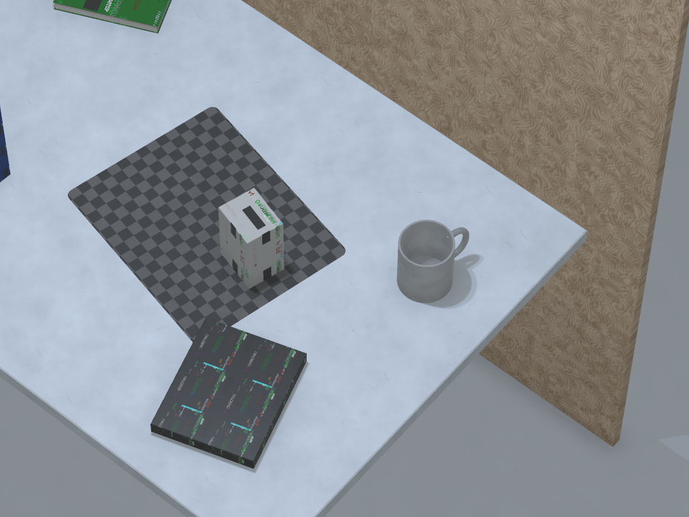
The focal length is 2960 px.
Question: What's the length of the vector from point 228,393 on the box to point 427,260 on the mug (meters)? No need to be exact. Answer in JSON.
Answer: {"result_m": 0.4}

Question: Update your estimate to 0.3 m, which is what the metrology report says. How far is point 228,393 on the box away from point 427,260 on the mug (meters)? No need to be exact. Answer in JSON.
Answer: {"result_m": 0.3}

